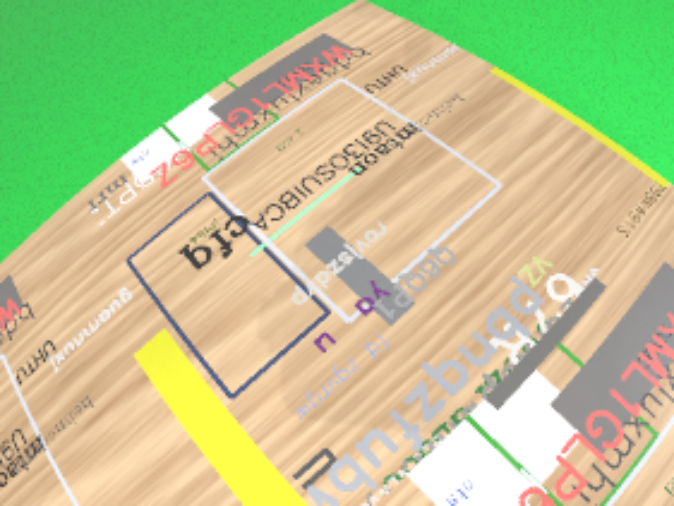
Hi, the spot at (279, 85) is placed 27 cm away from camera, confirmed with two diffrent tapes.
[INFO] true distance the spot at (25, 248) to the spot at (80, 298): 6 cm.
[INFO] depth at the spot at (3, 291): 23 cm.
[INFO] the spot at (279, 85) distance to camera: 27 cm.
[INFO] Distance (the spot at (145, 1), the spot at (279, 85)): 220 cm.
